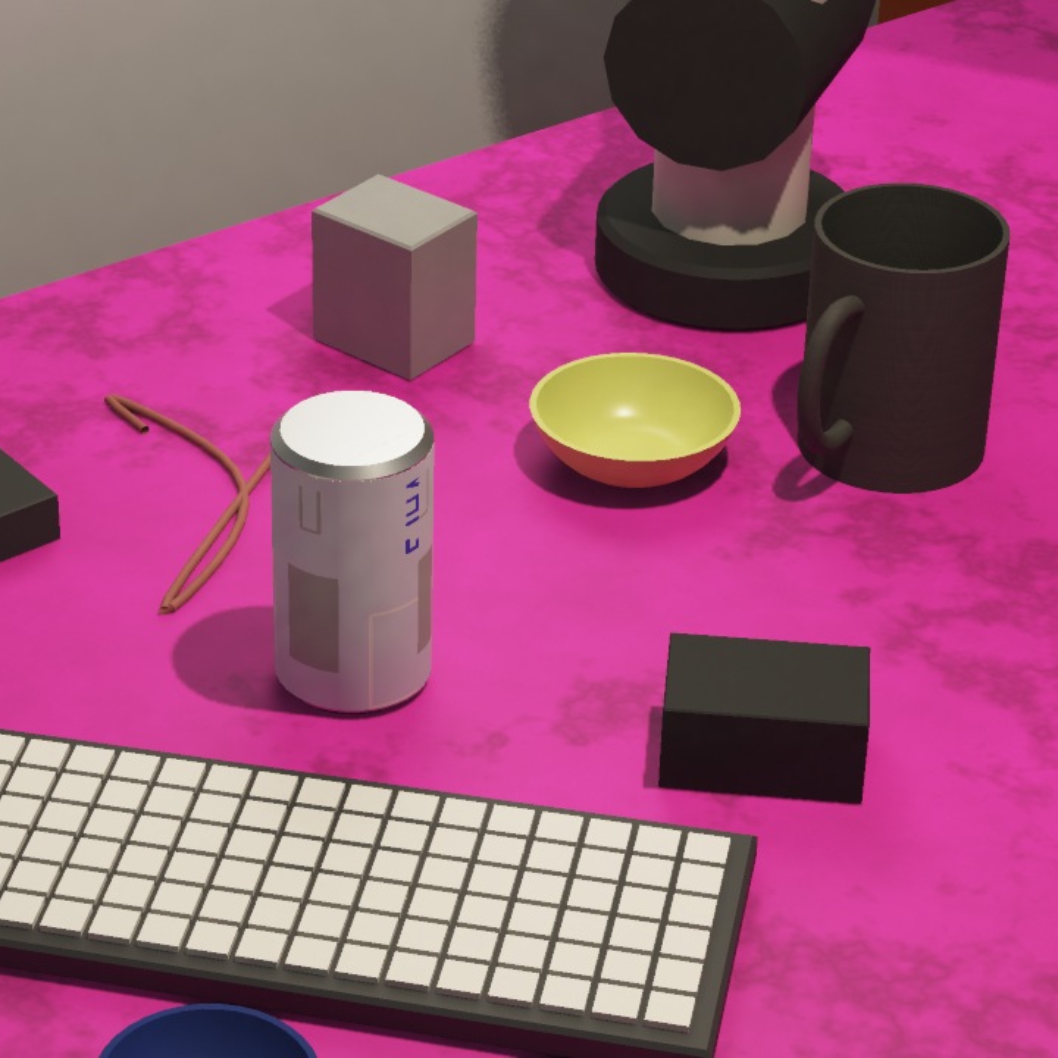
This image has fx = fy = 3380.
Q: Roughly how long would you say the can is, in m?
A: 0.13 m.
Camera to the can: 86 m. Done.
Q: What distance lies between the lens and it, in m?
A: Roughly 1.36 m. The 86 m figure must have the wrong number or unit.
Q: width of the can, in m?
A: Looks like 0.06 m.
